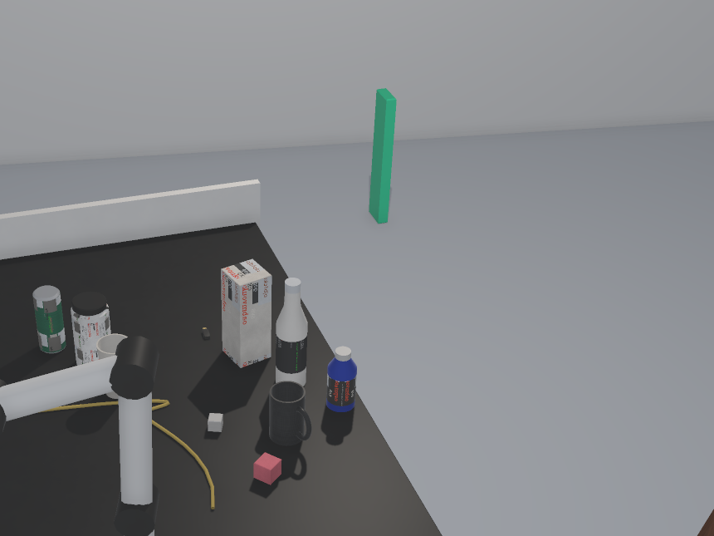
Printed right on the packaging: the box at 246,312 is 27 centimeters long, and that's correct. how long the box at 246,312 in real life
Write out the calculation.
Physical size = 27.0 cm, as given
There's nothing to calculate: the length is 27.0 cm.
